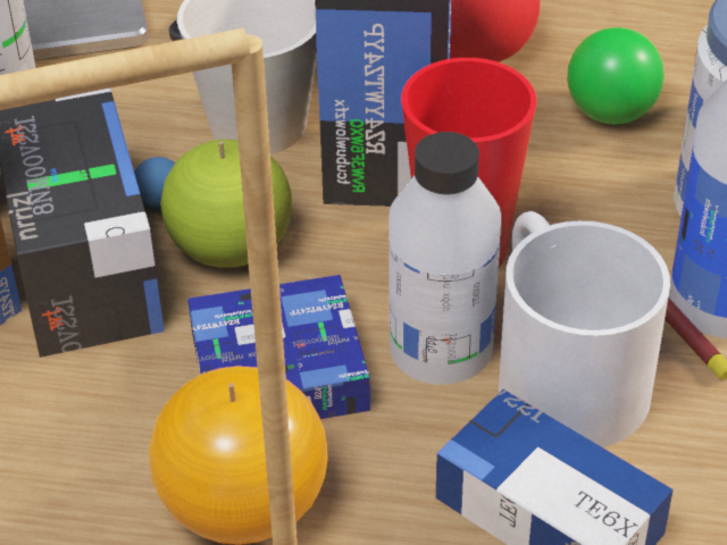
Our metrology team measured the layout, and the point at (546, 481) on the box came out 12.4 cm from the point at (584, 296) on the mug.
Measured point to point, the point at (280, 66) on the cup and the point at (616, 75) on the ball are 19.4 cm apart.
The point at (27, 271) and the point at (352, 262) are 18.4 cm apart.
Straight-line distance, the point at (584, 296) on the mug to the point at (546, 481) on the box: 12.4 cm.
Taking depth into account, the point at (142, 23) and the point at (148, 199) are 17.5 cm apart.
